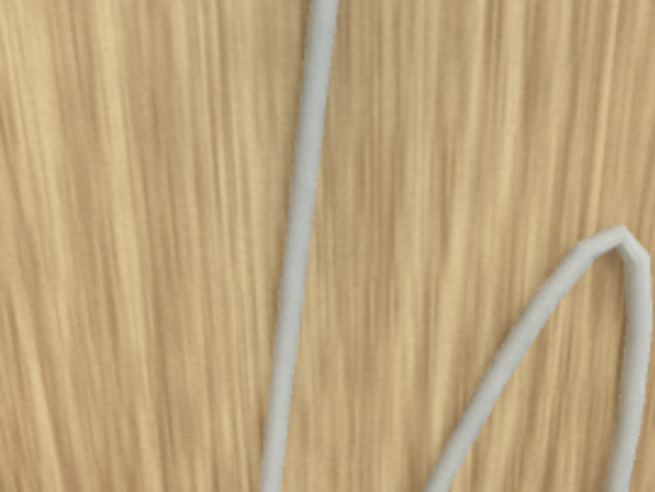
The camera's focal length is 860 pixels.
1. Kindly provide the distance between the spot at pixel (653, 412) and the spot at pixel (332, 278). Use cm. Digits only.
4.8
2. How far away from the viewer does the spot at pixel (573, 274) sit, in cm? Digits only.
10.6
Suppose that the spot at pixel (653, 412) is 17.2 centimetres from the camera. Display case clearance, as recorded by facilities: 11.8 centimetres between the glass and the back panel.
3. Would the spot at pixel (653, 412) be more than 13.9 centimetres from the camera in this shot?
yes
